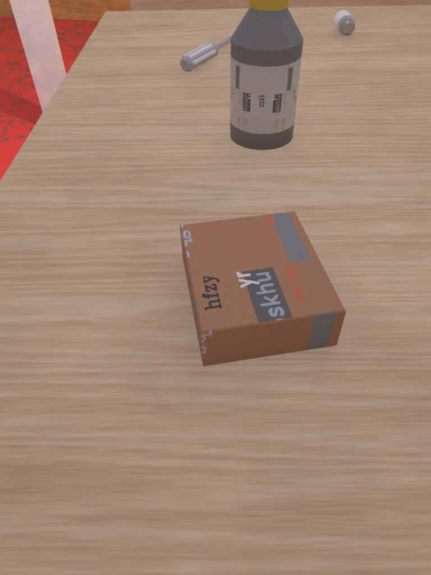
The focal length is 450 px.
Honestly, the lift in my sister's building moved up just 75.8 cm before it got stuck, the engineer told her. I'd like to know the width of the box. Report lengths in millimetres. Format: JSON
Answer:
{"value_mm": 74}
